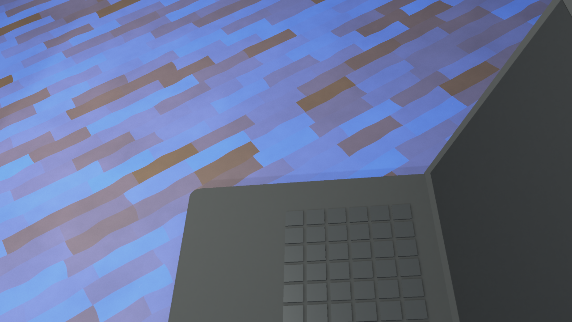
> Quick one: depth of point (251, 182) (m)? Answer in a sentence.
It's 0.577m away.
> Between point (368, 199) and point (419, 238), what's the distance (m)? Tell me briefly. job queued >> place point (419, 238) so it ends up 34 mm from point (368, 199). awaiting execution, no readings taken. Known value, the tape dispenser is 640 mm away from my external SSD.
Roughly 0.06m.
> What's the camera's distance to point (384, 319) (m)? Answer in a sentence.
I'd say 0.447m.
